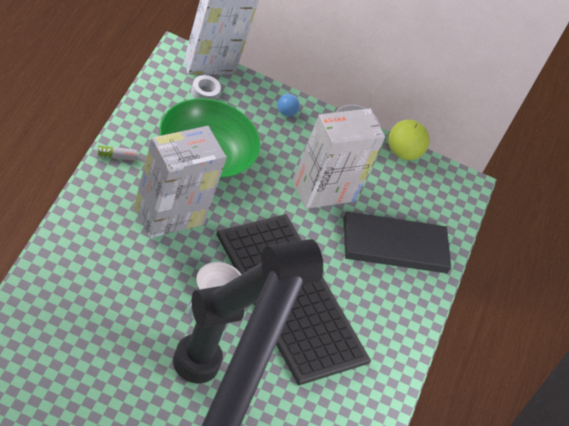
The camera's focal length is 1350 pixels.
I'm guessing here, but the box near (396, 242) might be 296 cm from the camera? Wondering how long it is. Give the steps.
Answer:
Depth: about 226.0 cm
Opposite edges: (344, 234), (449, 250)
Span in pixels = sqrt((449 - 344)^2 + (250 - 234)^2) = 106 px
Real span = depth * span in pixels / focal length = 226.0 * 106 / 1350 = 17.7 cm
